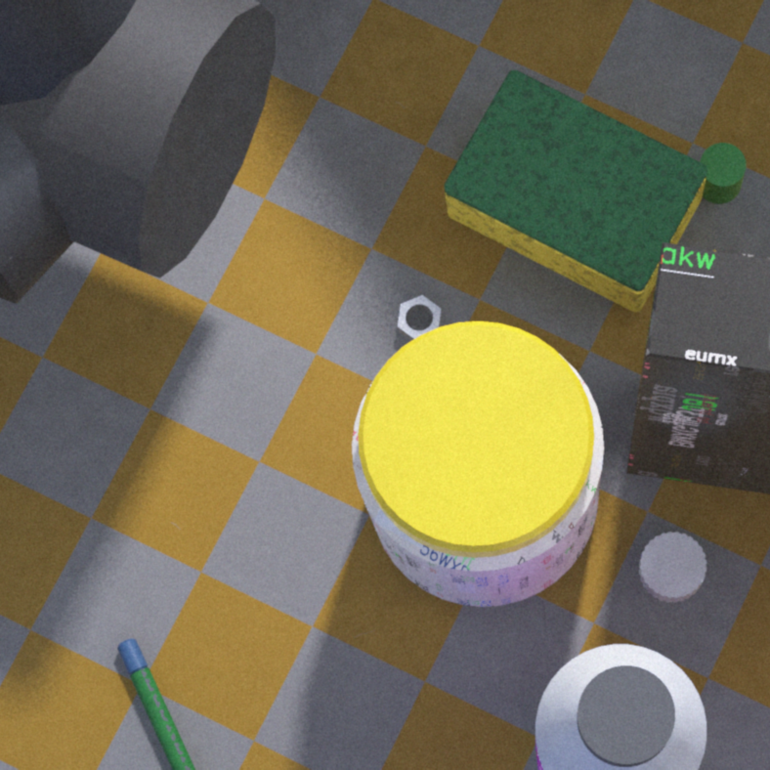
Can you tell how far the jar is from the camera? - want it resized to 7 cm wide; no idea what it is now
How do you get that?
True size ≈ 8.7 cm
Opposite edges: (352, 449), (600, 477)
Apparent size = √((600 − 352)² + (477 − 449)²) = 250 px
Focal length ≈ 2250 px
Distance = focal length × true size / apparent size = 2250 × 8.7 / 250 = 78.3 cm
